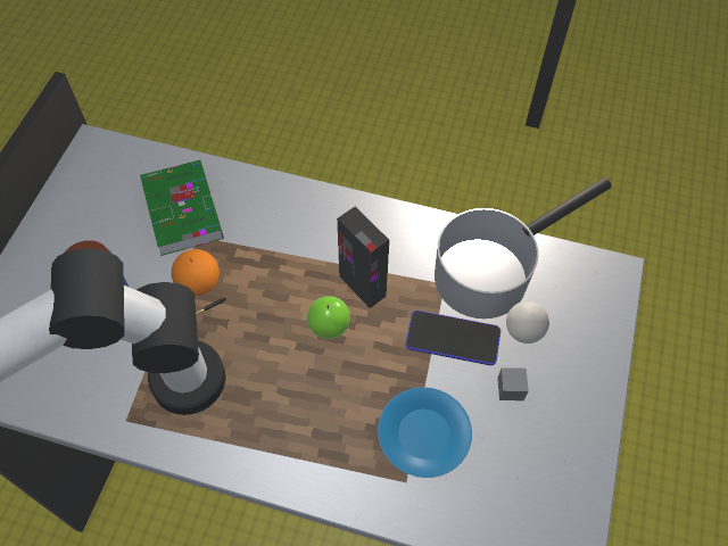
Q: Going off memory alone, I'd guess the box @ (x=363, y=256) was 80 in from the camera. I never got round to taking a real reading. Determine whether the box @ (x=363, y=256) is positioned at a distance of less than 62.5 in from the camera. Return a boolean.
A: True
